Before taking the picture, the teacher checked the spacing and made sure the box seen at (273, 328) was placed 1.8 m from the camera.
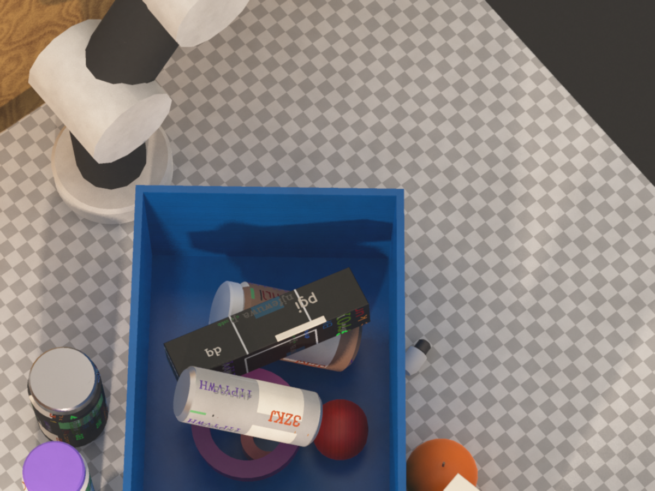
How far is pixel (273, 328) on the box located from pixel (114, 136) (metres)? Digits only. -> 0.2
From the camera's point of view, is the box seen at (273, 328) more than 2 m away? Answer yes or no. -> no
